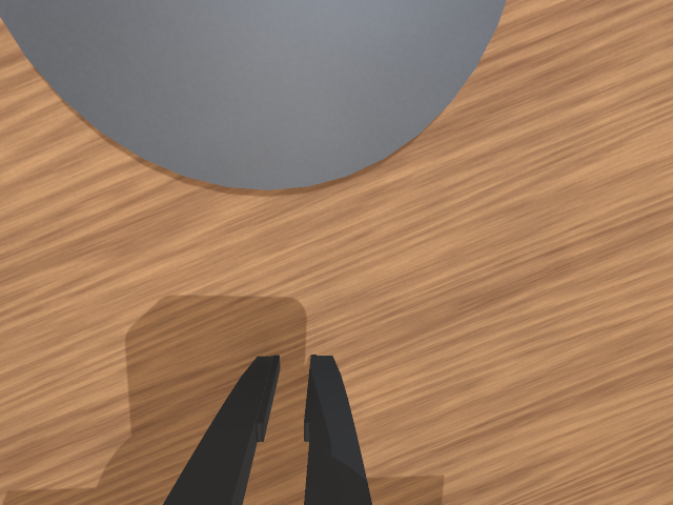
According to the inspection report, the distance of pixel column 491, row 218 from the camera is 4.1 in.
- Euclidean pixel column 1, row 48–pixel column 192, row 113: 1.5 in
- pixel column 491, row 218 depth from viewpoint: 4.1 in
